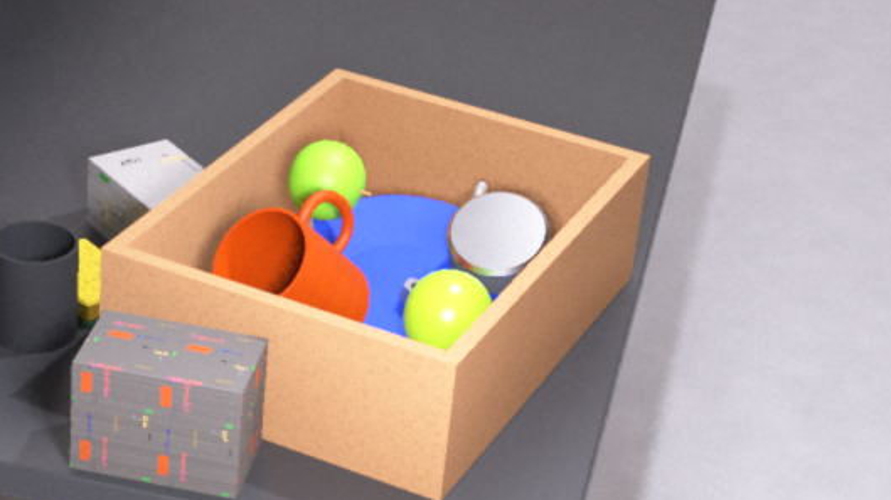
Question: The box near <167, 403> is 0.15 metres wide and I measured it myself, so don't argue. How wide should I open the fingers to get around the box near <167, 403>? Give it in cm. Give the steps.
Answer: True span = 15.0 cm (given)
No estimate is needed, so the answer is 15.0 cm.
